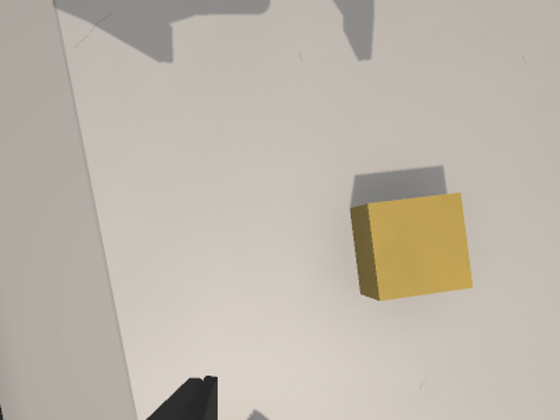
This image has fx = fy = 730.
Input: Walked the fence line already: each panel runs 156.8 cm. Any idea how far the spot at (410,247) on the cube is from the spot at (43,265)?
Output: 103.3 cm.
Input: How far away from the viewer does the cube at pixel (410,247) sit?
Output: 38.8 cm.
